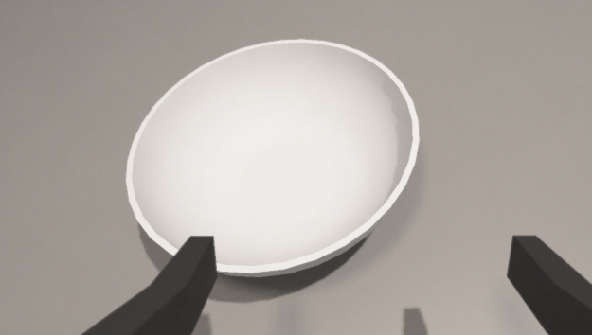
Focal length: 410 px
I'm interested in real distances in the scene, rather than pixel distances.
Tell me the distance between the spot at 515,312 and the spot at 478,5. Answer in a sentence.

Taking depth into account, the spot at 515,312 and the spot at 478,5 are 25.3cm apart.

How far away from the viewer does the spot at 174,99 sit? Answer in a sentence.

The camera sees the spot at 174,99 at a depth of 25.2cm.

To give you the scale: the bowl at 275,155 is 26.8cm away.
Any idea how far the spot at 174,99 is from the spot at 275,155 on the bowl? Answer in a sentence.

The direct distance between the spot at 275,155 on the bowl and the spot at 174,99 works out to 7cm.

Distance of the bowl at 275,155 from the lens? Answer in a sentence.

The depth at the bowl at 275,155 is 26.8cm.

